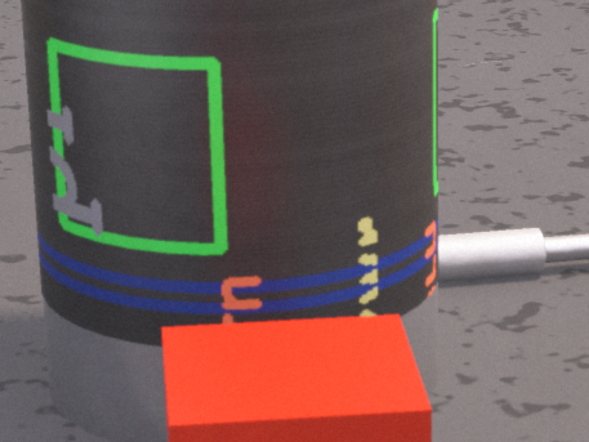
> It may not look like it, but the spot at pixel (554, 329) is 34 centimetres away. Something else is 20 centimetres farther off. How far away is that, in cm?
54 centimetres
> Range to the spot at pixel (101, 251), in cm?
29.6 centimetres
